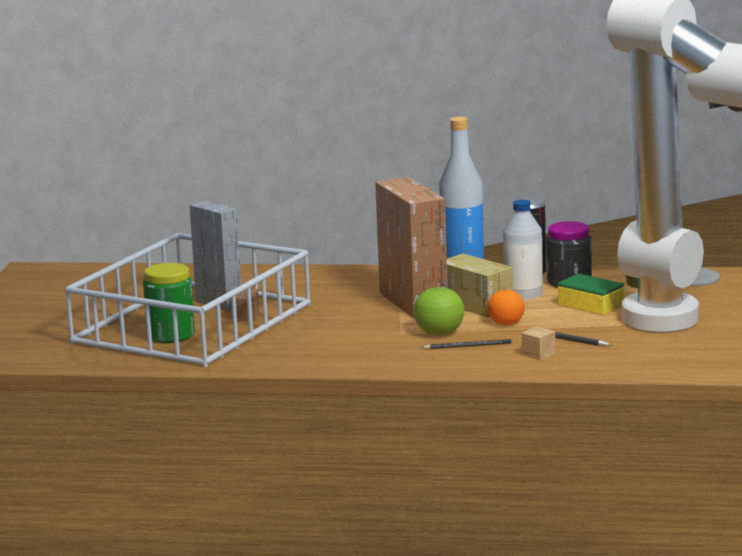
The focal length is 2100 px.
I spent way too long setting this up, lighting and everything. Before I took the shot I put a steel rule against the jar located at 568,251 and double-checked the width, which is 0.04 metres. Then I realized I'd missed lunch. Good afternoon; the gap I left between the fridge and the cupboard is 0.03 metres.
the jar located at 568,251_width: 0.04 metres
